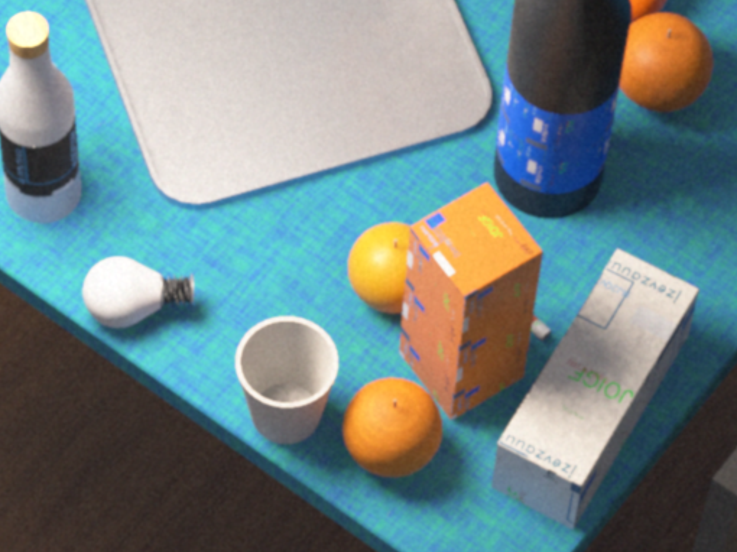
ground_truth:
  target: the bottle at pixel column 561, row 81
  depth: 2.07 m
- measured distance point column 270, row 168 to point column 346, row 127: 0.06 m
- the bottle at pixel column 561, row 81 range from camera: 2.07 m
